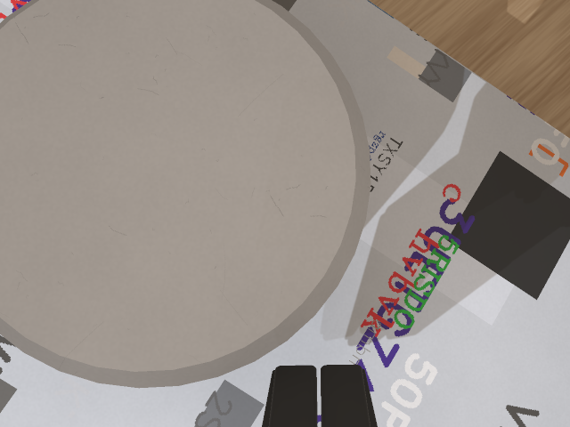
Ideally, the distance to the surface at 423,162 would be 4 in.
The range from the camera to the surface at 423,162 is 5 in.
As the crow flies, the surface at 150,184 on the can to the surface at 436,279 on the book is 3 in.
